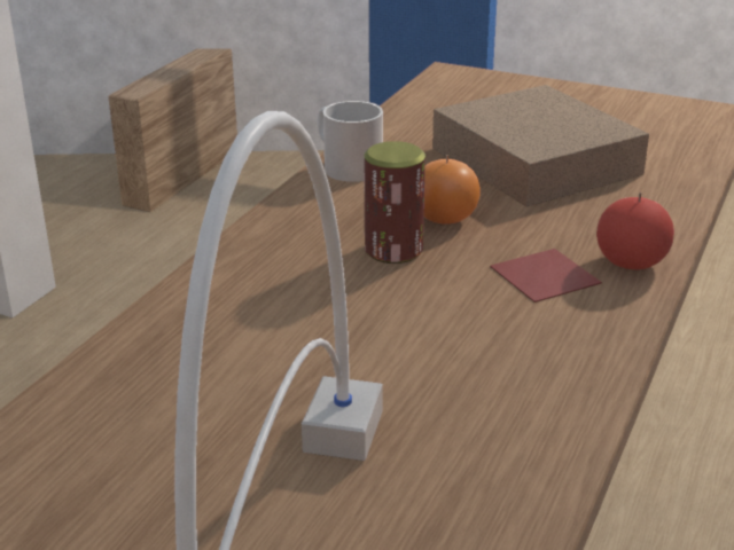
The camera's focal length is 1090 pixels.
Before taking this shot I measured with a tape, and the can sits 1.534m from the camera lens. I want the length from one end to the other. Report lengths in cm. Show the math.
Depth = 153.4 cm (your figure)
Endpoints: (394, 141), (394, 262)
Size in pixels = 262 - 141 = 121 px
True size = depth * size in pixels / focal length = 153.4 * 121 / 1090 = 17.0 cm
